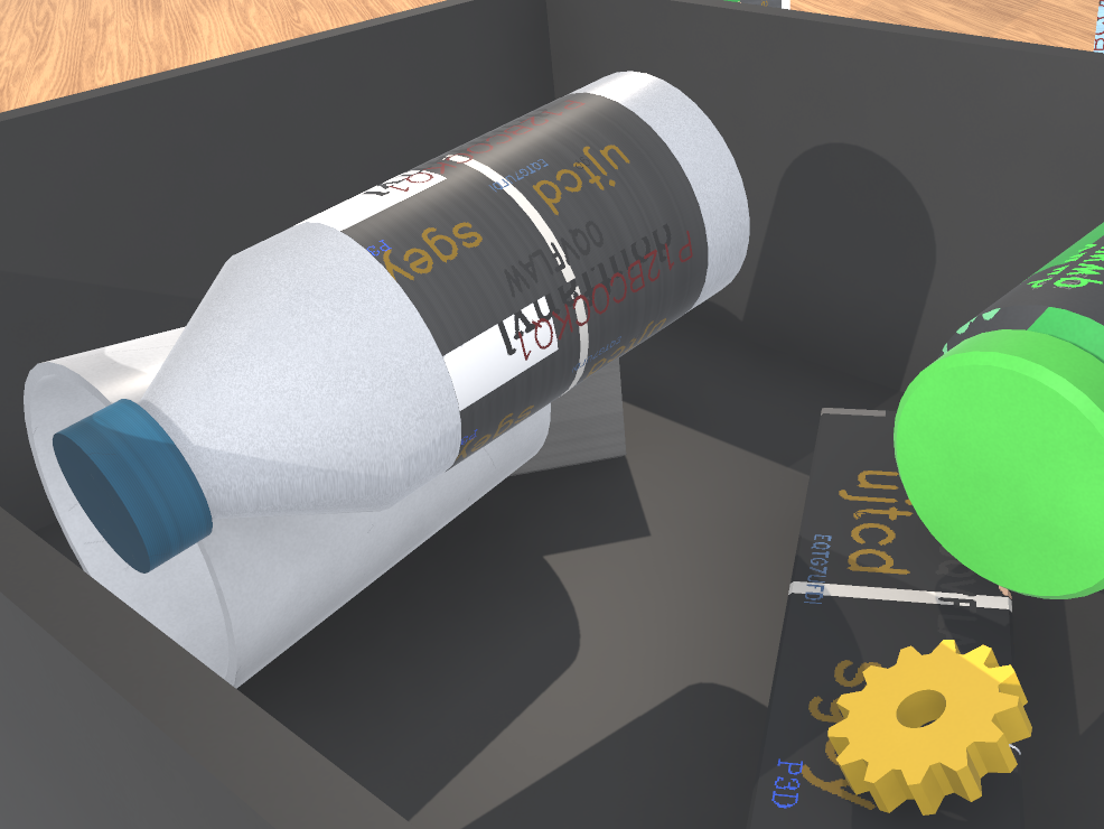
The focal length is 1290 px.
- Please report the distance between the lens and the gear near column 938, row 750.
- ~0.22 m
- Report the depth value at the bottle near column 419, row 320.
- ~0.24 m
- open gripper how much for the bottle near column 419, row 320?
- ~0.06 m
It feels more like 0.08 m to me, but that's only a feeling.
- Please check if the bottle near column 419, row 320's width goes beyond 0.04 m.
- yes
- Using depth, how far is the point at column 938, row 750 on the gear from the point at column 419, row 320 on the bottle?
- ~0.12 m
